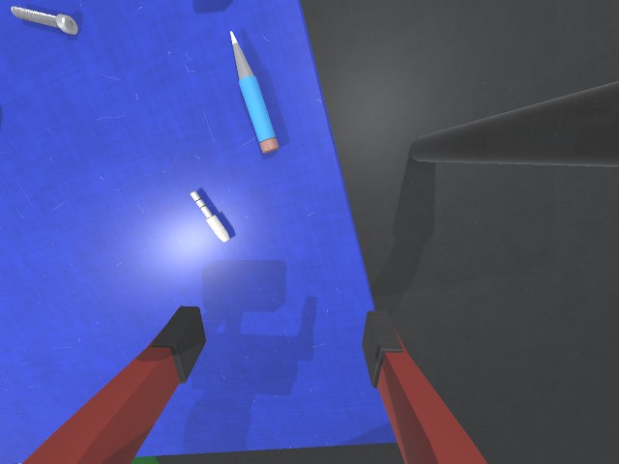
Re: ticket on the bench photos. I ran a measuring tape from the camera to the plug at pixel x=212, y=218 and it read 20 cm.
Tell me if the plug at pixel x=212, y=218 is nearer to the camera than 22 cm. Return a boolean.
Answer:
True
